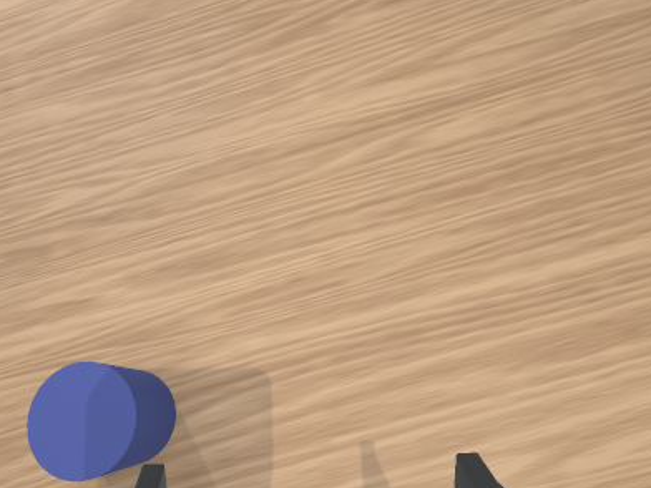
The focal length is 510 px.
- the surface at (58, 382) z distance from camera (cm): 21.9
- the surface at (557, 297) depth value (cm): 29.3
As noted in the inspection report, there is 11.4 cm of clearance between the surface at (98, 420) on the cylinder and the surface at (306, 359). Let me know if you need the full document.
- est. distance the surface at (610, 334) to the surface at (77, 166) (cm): 33
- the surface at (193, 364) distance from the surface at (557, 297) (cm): 20.4
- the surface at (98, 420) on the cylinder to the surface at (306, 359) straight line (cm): 11.4
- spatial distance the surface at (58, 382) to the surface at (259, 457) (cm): 11.2
